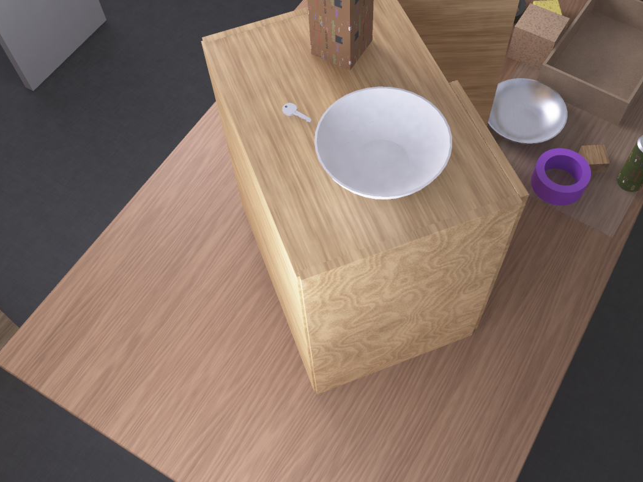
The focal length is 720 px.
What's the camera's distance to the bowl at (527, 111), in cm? 158.1
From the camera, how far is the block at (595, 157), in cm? 148
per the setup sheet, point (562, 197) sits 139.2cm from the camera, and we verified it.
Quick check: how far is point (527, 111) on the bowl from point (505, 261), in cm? 37.1
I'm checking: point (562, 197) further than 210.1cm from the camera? no
